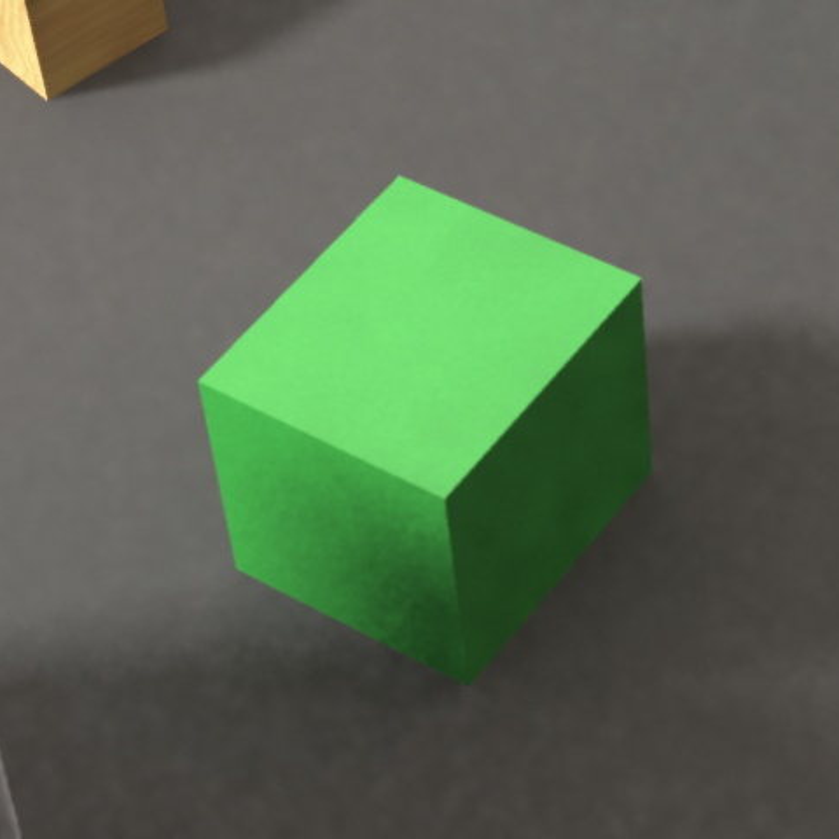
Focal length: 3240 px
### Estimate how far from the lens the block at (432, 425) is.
426 millimetres

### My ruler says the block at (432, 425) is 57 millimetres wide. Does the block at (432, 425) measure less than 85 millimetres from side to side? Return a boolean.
true

